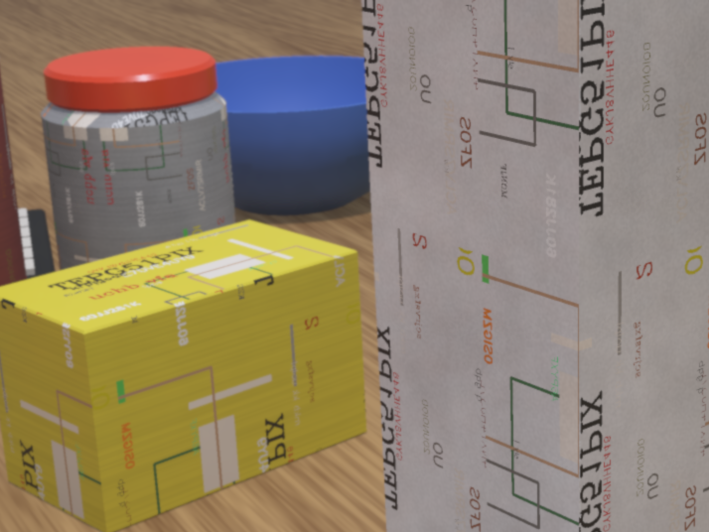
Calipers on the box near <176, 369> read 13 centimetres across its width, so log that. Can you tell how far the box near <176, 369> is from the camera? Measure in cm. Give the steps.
Real size ~ 13.0 cm (from the question)
Edge pixels: (0, 425), (361, 328)
Apparent size = sqrt((361 - 0)**2 + (425 - 328)**2) = 374 px
Focal length ~ 1660 px
Depth = focal length * real size / apparent size = 1660 * 13.0 / 374 = 57.7 cm
